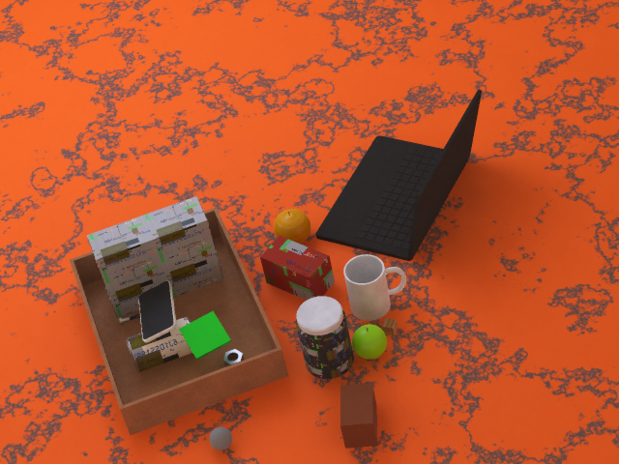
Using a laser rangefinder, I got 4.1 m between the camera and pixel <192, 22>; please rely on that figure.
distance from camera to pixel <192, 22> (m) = 4.1
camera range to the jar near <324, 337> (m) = 3.06
